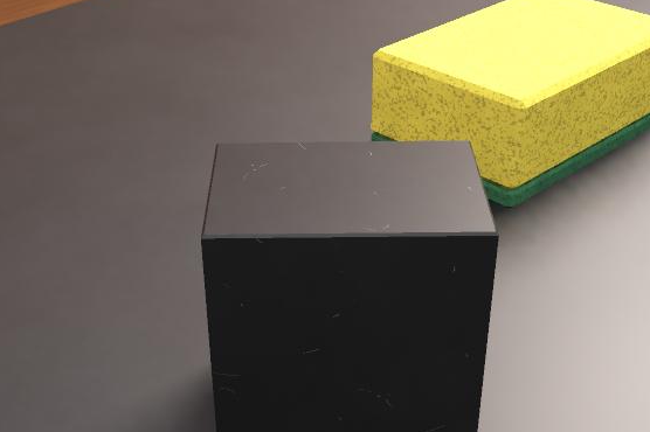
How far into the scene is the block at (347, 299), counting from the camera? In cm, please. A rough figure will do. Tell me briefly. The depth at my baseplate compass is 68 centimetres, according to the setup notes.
Approximately 21 centimetres.

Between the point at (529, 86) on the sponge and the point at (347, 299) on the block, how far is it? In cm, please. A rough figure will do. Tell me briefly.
approx 14 centimetres

